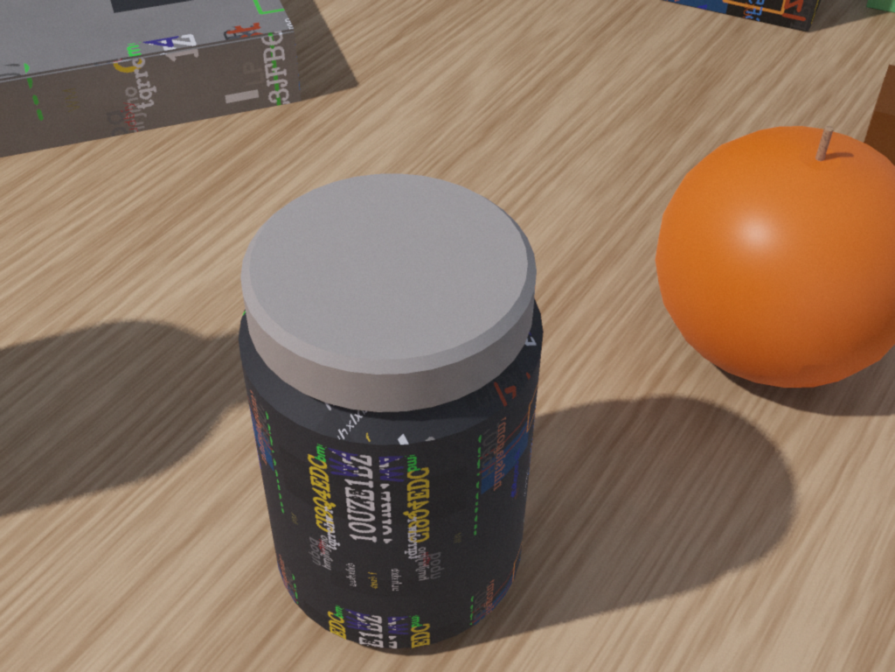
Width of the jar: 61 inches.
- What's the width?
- 61 inches can't be right. It looks like about 2.5 inches.
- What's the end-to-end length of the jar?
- about 4.7 inches
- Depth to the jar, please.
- about 8.6 inches
